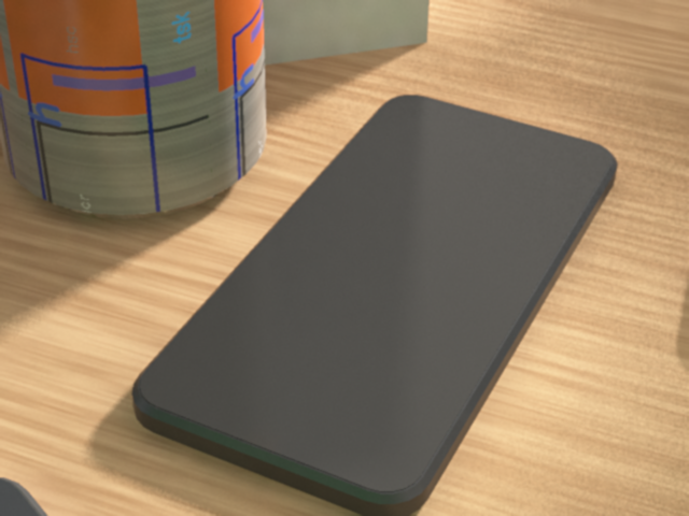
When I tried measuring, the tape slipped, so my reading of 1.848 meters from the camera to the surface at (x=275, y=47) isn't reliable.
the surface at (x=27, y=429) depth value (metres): 0.301
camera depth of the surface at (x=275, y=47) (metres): 0.425
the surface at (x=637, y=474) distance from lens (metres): 0.293
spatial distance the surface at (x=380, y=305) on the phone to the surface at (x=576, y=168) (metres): 0.082
